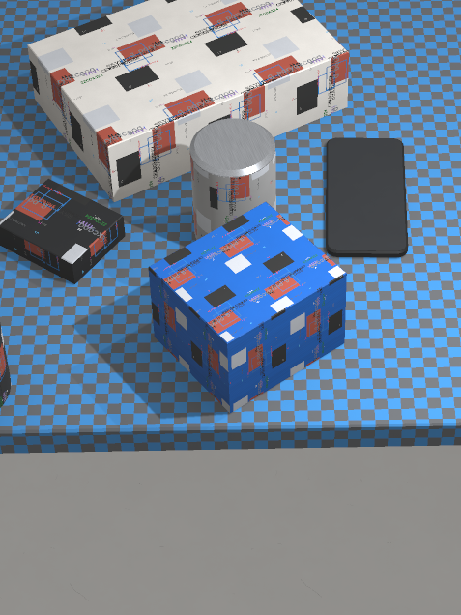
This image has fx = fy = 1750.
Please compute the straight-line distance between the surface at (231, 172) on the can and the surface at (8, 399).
0.27 m.
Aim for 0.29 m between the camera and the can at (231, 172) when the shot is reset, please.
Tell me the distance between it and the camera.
1.48 m.
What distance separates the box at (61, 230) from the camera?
1.56 m.
